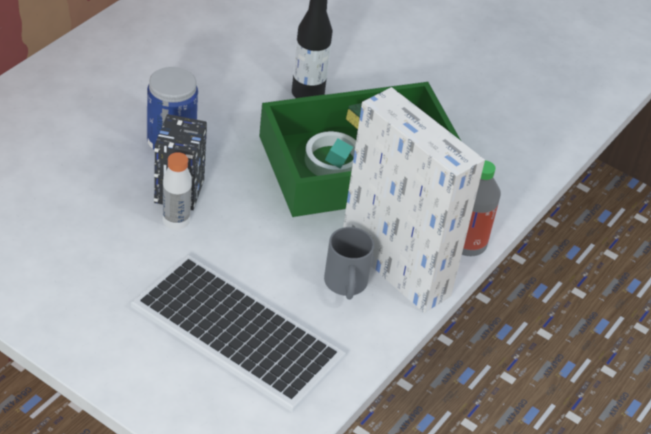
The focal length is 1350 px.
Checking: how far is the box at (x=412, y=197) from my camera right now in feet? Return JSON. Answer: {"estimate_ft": 6.4}
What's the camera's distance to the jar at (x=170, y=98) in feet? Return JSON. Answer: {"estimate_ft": 7.1}
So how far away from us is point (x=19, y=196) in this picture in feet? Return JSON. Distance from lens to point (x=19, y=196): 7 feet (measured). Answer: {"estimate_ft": 7}
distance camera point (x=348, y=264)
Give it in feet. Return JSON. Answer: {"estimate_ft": 6.6}
